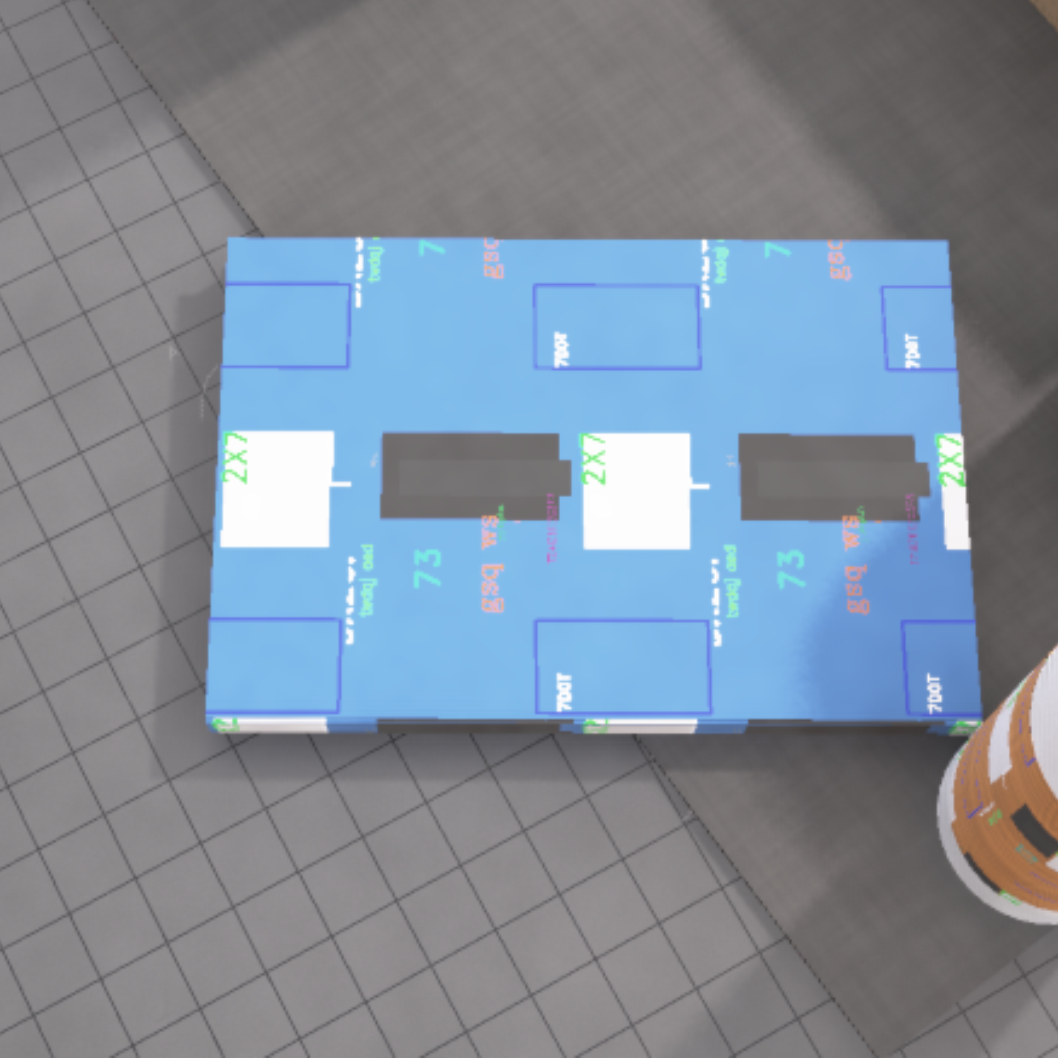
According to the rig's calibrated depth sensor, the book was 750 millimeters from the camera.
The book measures 177 millimeters across.
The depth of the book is 750 millimeters.
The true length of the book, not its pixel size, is 256 millimeters.
